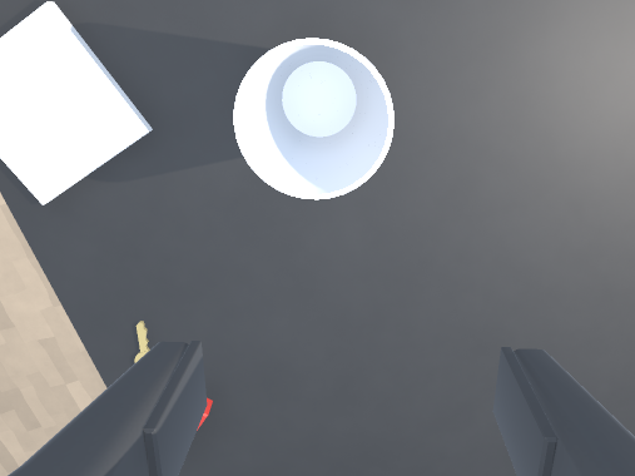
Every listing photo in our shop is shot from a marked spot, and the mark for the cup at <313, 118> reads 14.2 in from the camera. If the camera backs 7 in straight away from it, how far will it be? 21.2 in
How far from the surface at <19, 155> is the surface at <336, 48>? 10 in
